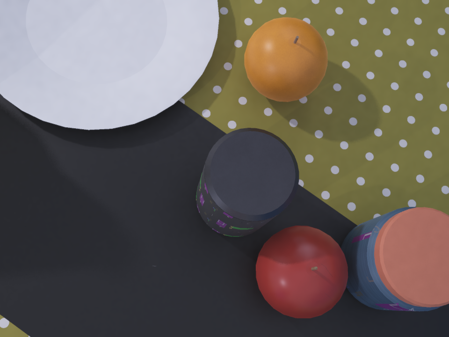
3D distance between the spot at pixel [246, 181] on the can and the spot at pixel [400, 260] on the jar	13.5 centimeters
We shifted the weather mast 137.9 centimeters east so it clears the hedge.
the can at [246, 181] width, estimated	7.2 centimeters
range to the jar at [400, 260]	42.4 centimeters
